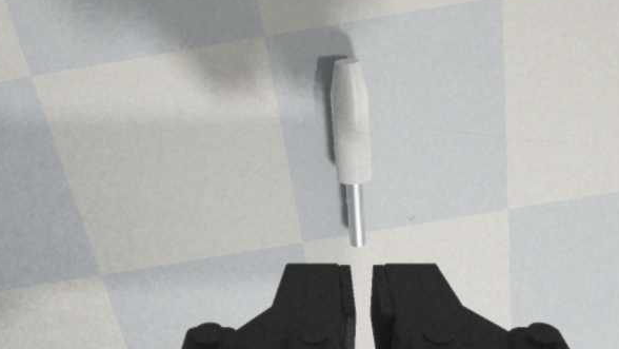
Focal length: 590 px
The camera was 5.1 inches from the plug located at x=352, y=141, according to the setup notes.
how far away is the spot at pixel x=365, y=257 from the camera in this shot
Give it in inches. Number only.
5.9
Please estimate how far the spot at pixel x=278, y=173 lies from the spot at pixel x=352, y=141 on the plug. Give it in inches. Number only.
0.8
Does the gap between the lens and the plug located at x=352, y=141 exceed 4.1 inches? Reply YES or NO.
YES
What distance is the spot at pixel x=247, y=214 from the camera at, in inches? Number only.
5.7
